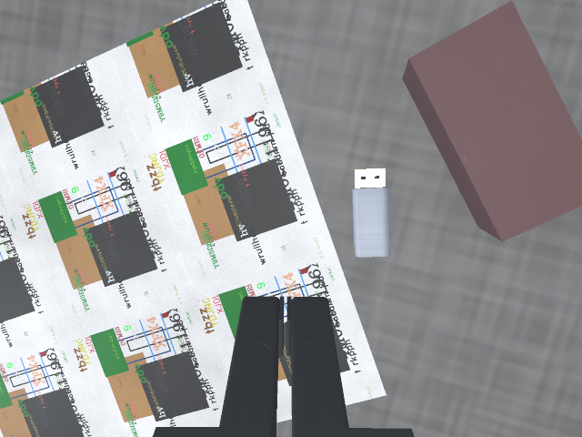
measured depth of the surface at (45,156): 25 cm
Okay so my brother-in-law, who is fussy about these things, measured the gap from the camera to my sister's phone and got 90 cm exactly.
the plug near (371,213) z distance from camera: 22 cm
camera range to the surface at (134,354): 26 cm
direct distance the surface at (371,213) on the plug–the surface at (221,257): 8 cm
